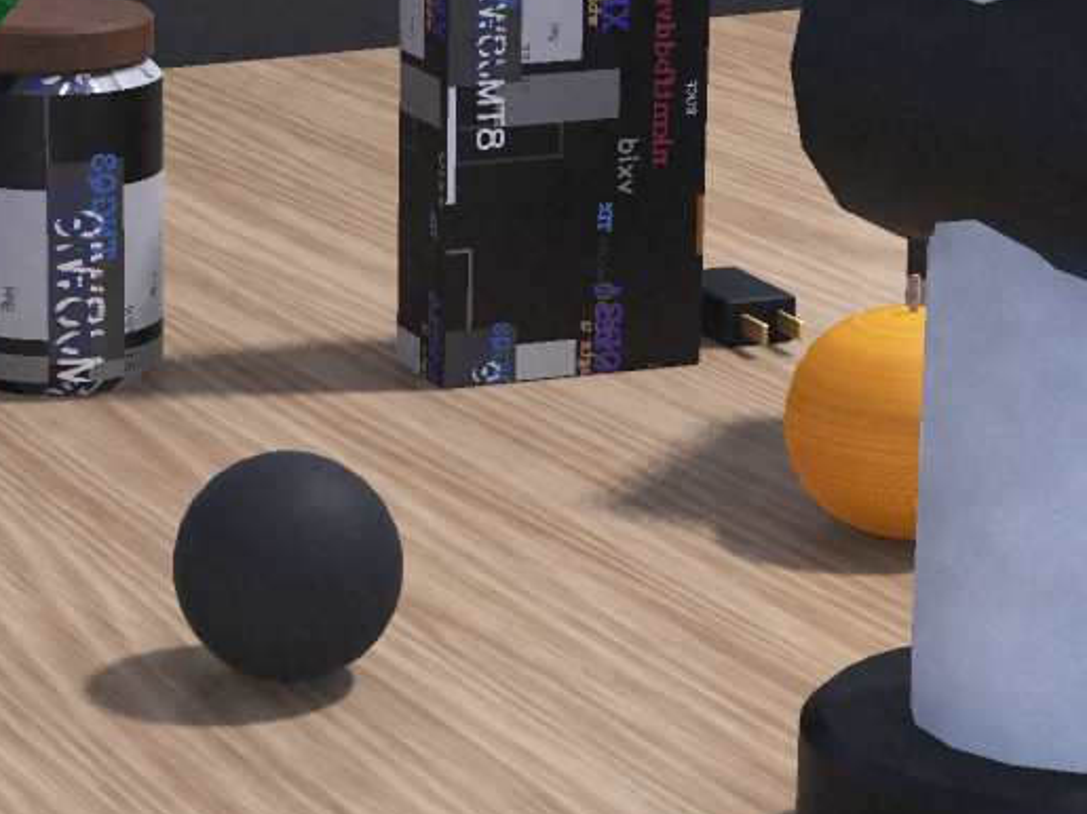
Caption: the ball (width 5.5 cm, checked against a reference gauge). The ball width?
5.5 cm
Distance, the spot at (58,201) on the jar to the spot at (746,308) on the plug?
I get 23.4 cm.
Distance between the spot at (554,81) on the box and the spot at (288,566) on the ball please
Straight line: 31.6 cm.
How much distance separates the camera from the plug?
It's 126 cm away.
